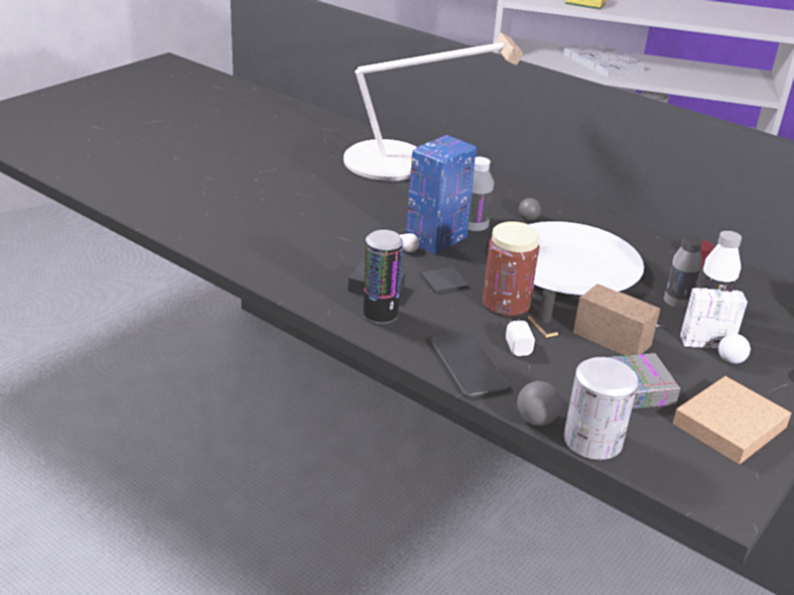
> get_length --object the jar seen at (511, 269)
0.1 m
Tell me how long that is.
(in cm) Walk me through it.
Real size = 10.0 cm (given)
Answer: 10.0 cm
